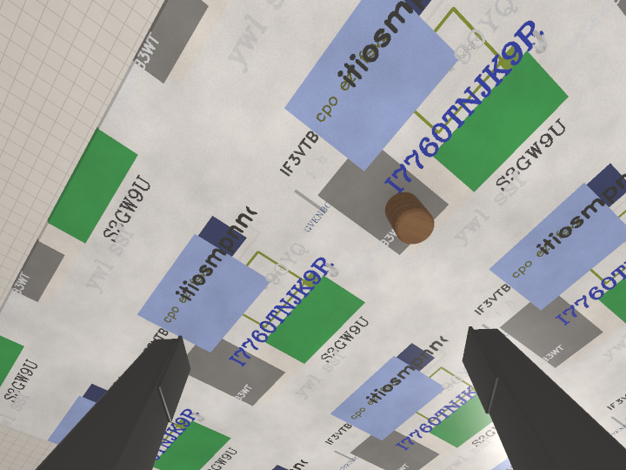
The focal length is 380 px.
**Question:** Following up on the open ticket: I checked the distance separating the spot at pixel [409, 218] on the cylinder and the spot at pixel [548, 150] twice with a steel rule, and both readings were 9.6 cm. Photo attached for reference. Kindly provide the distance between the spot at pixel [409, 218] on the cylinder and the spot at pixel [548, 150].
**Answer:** 9.6 cm

